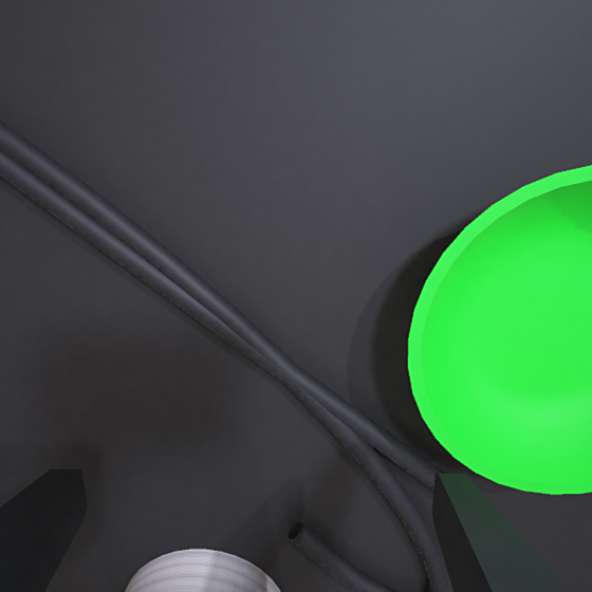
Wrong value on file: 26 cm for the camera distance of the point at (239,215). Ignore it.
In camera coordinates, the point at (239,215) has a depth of 12.3 cm.
